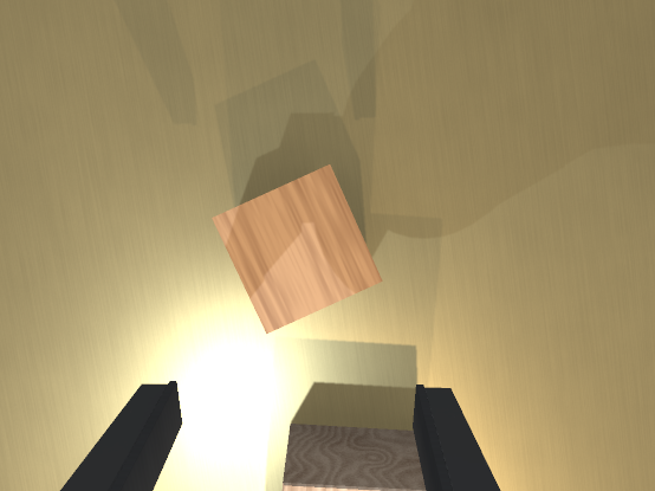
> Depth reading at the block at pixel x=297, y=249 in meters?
0.16
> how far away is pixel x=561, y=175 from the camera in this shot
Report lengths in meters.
0.206
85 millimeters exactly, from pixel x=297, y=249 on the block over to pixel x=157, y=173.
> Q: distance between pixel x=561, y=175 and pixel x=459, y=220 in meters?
0.052
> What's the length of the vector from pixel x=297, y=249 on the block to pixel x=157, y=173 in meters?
0.085
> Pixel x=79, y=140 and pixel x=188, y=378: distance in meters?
0.118
